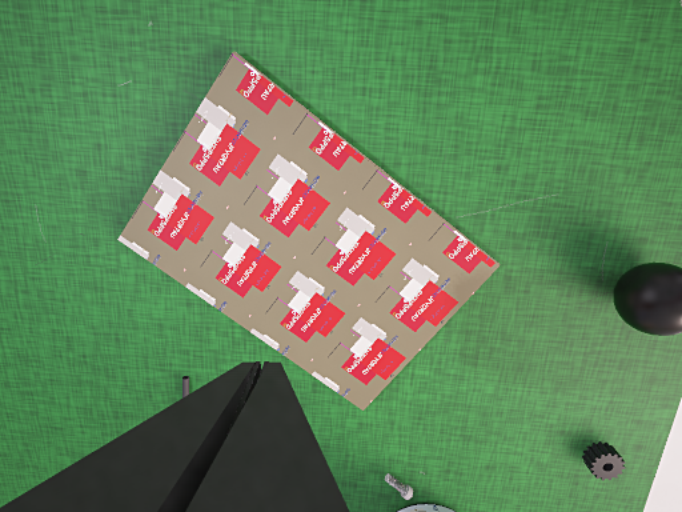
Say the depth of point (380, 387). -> Approx. 27.2 centimetres
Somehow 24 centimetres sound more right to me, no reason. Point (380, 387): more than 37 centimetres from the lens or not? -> No
